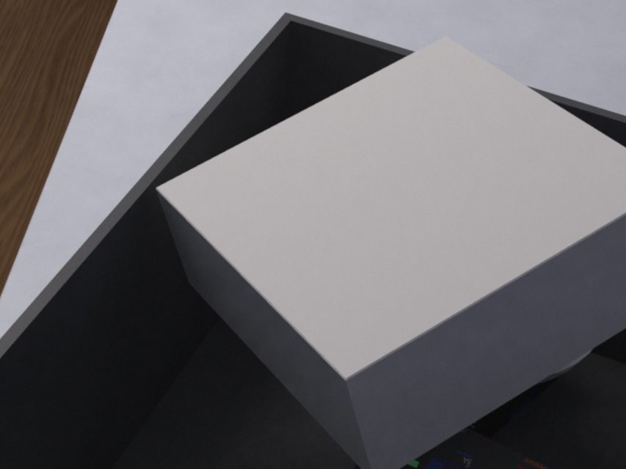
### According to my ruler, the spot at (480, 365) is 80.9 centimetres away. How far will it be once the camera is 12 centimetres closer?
68.9 centimetres

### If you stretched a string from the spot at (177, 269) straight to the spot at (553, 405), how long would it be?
30.4 centimetres

